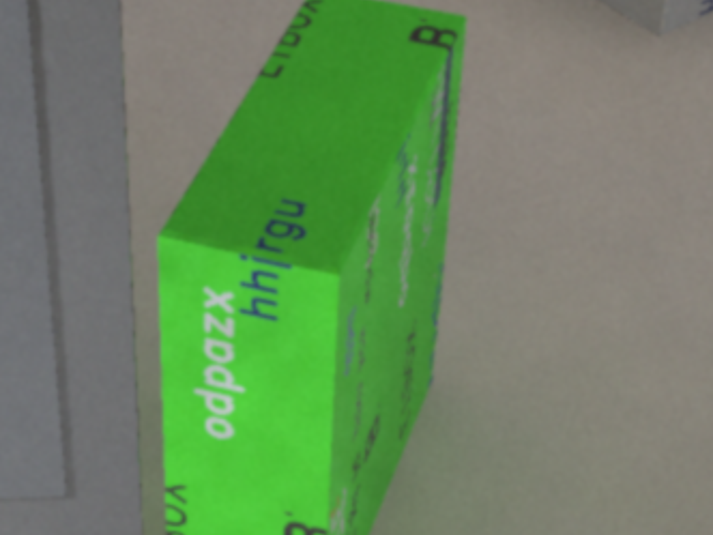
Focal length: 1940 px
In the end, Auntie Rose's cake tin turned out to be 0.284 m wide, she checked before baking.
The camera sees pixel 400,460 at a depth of 0.365 m.
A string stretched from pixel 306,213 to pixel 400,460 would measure 0.093 m.
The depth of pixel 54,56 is 0.194 m.
